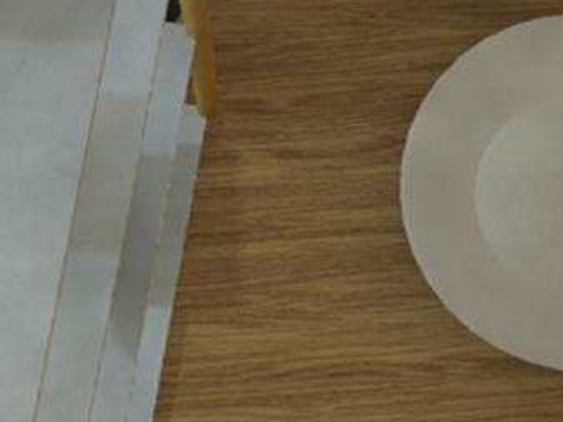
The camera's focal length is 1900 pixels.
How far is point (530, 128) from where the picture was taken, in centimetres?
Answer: 124.9 cm.
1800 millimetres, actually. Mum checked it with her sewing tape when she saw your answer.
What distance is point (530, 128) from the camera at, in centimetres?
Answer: No need to estimate: it's 180 cm.
